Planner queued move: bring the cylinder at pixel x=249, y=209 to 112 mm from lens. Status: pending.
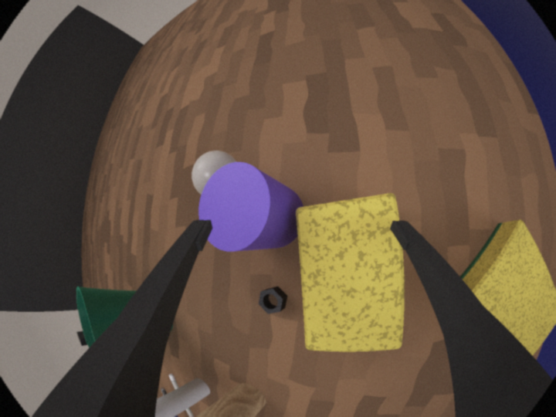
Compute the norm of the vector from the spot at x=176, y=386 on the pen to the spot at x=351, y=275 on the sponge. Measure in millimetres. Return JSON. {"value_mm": 309}
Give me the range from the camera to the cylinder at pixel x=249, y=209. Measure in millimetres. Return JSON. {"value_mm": 106}
